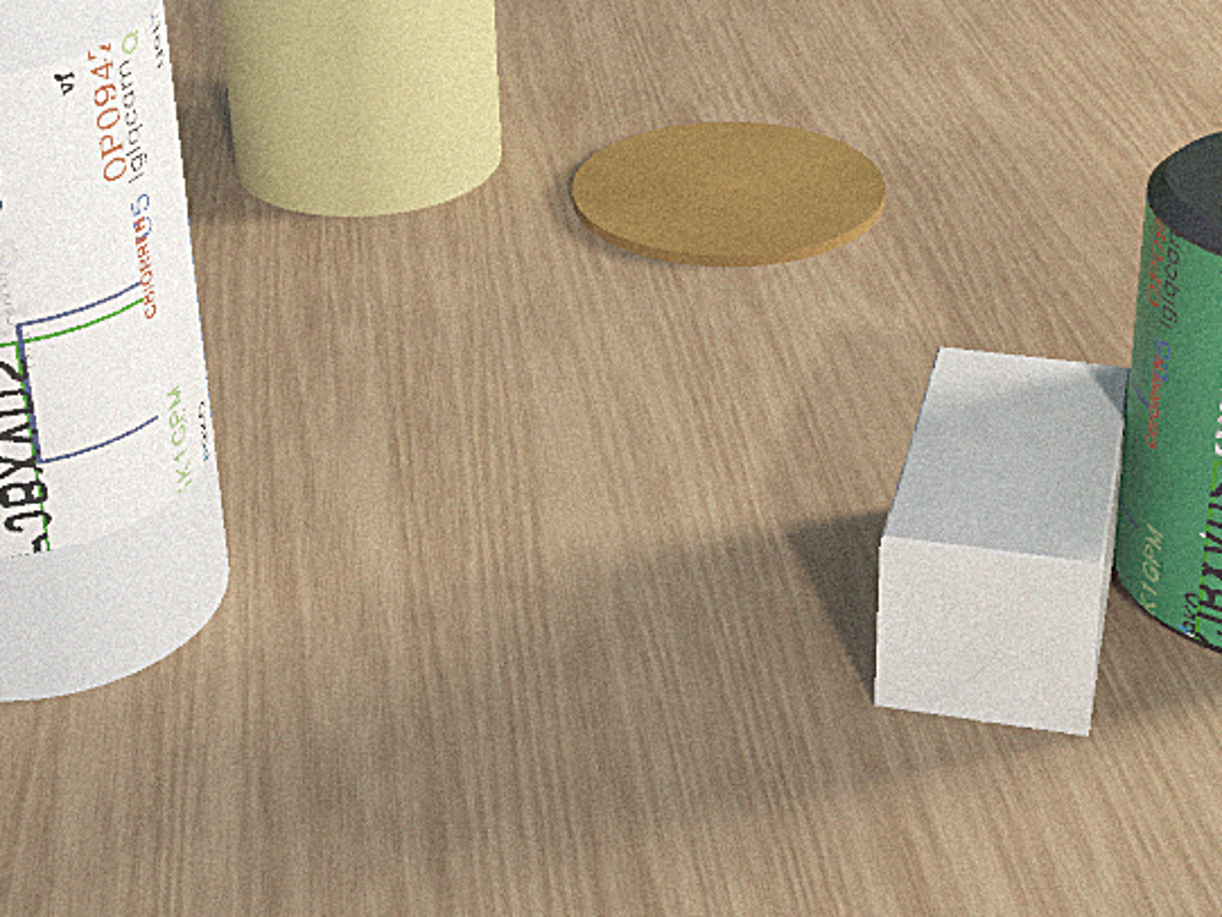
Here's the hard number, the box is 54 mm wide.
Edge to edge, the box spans 54 mm.
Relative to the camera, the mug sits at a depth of 800 mm.
